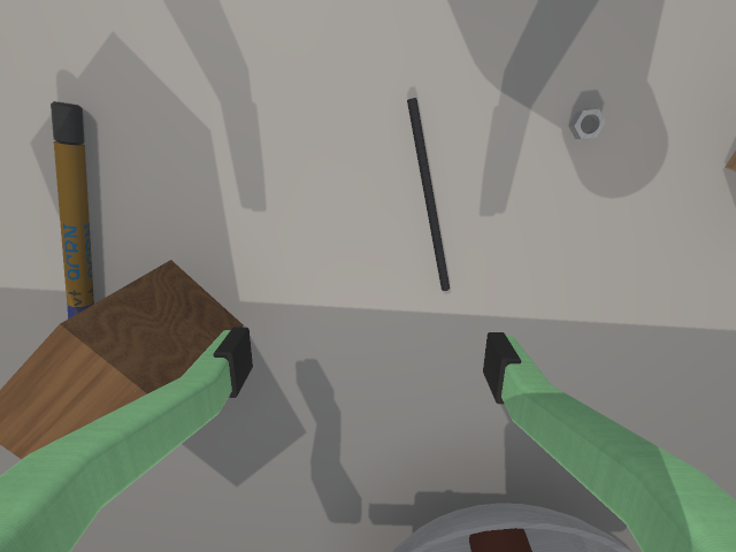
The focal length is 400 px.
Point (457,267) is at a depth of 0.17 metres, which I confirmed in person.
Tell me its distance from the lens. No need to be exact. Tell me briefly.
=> The z-distance from the camera to point (457,267) is 0.17 metres.
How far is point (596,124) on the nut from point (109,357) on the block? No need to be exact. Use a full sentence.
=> The vector from point (596,124) on the nut to point (109,357) on the block has a length of 0.18 metres.
